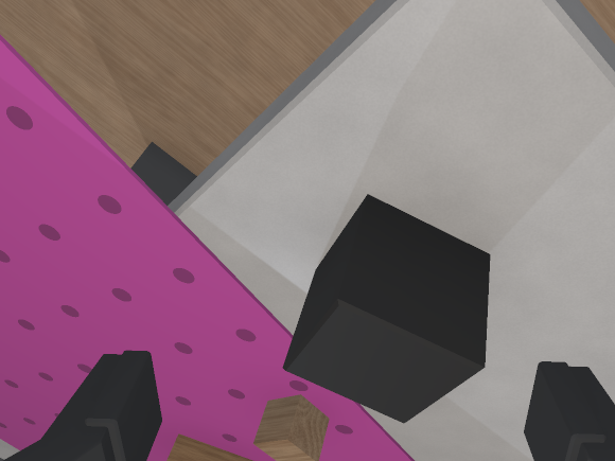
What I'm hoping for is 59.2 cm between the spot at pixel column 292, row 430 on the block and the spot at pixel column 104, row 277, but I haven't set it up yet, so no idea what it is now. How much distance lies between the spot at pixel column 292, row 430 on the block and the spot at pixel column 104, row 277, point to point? approx. 12.6 cm
